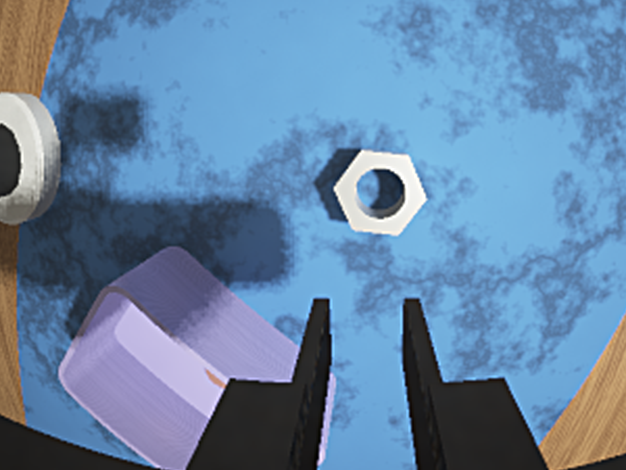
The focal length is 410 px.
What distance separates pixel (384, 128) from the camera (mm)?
201mm

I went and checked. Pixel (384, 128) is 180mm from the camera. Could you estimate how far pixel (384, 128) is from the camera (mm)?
180mm

